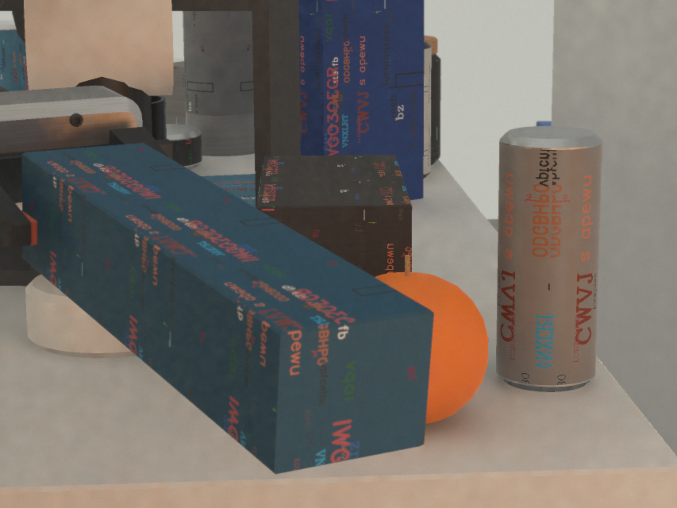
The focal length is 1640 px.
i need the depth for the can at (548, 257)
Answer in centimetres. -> 84 cm
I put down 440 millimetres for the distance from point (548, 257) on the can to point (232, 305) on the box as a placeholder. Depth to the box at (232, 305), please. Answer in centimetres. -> 41.9 cm
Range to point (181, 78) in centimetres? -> 173 cm
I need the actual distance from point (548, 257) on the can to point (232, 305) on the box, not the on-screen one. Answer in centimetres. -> 44.2 cm
